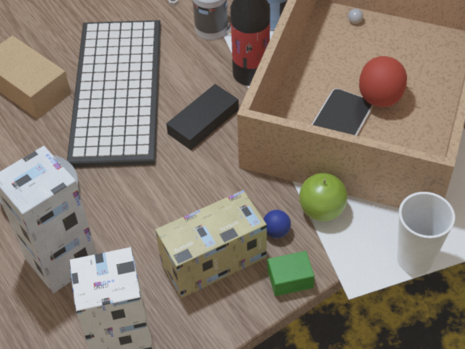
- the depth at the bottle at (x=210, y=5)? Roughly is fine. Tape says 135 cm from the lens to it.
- 135 cm
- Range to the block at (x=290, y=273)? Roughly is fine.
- 111 cm
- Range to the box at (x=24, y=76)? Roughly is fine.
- 129 cm
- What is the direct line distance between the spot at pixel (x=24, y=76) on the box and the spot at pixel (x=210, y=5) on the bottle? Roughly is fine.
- 30 cm
